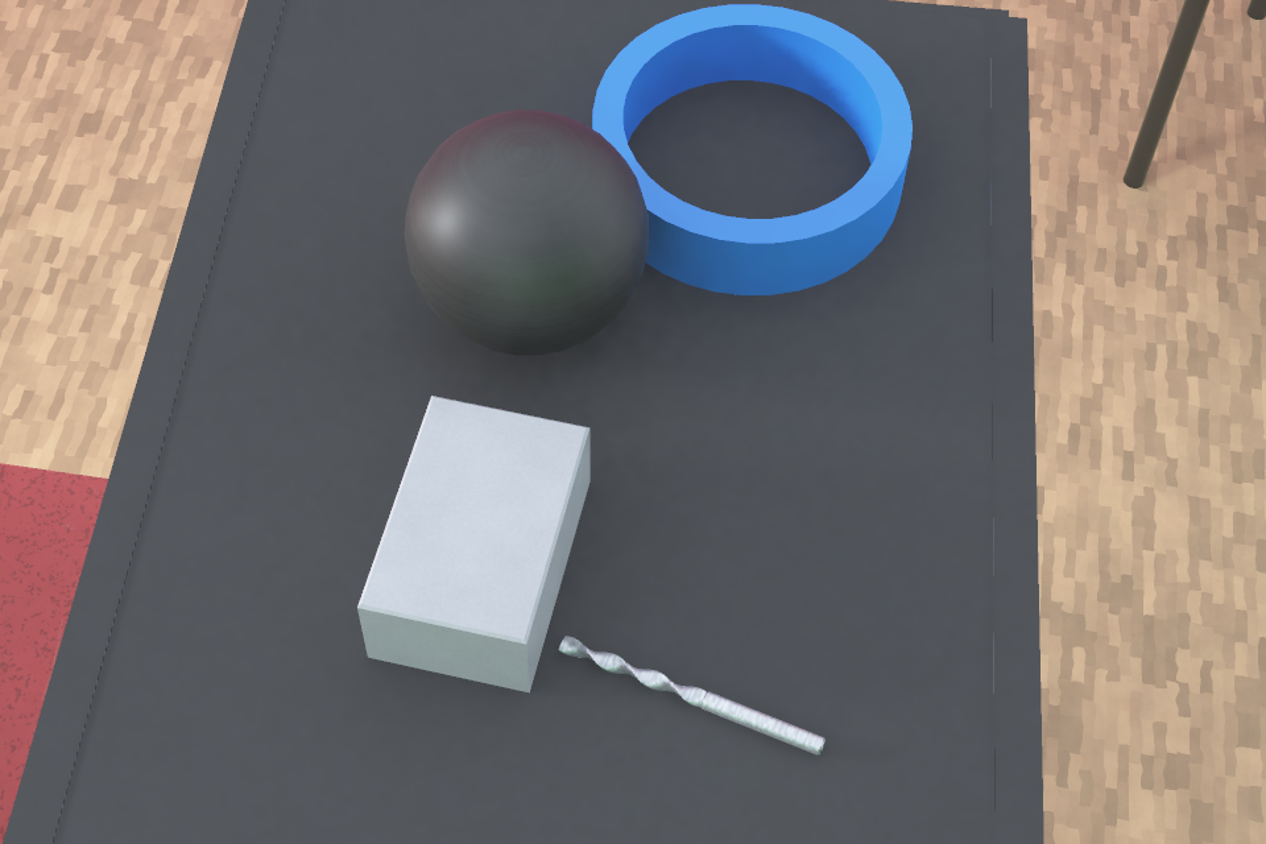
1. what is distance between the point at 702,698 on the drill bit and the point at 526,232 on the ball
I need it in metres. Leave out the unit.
0.126
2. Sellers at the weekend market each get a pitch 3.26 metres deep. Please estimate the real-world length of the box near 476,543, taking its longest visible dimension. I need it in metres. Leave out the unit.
0.069
